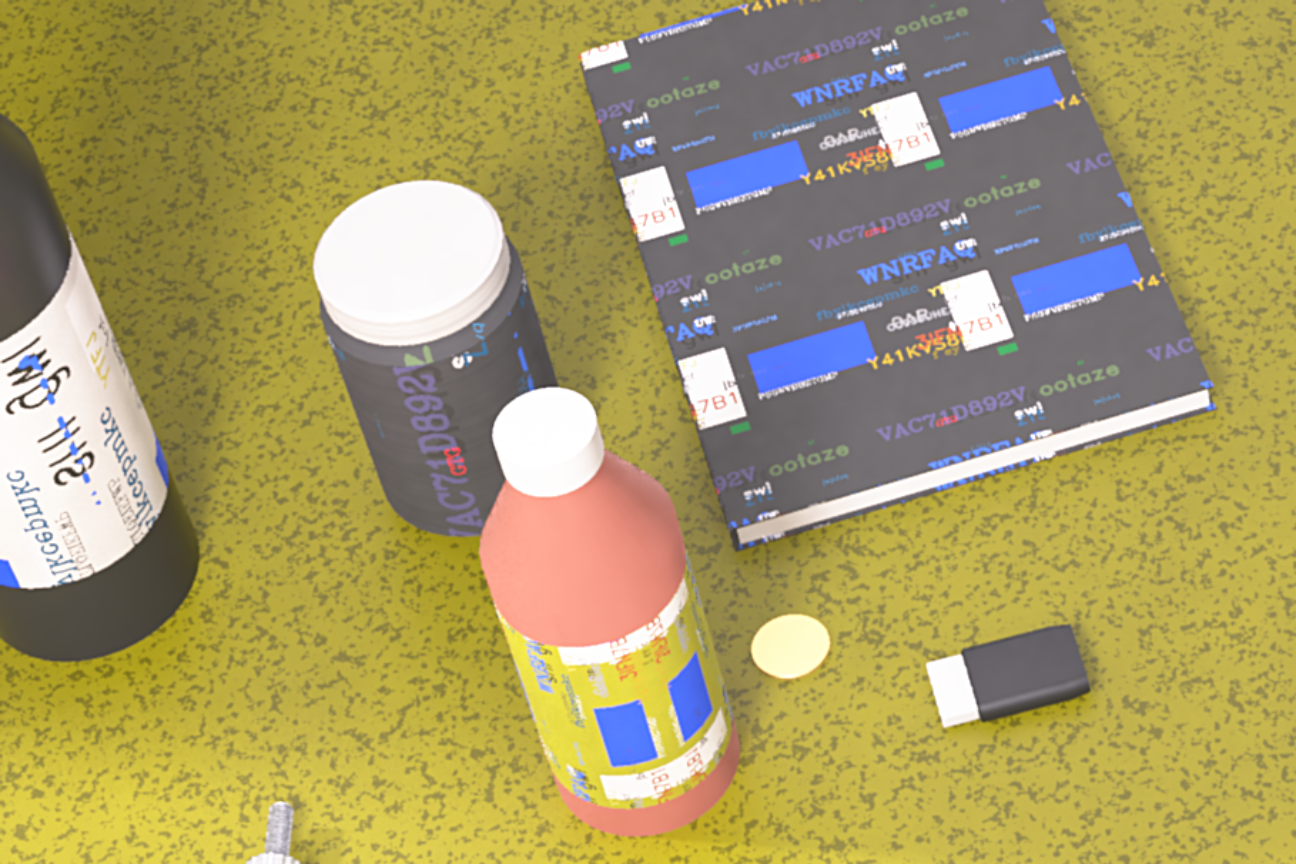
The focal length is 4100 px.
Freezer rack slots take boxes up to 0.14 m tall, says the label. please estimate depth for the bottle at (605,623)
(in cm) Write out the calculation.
True span ~ 5.9 cm
Edges: (507, 642), (694, 580)
Span in pixels = sqrt((694 - 507)**2 + (642 - 580)**2) = 197 px
Distance from the camera = focal length * true span / span in pixels = 4100 * 5.9 / 197 = 122.8 cm
